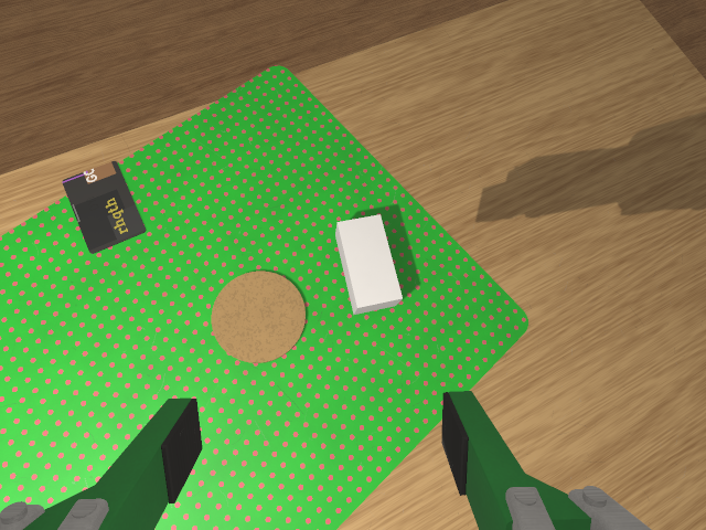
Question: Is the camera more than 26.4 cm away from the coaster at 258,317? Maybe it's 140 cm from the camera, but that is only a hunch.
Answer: yes

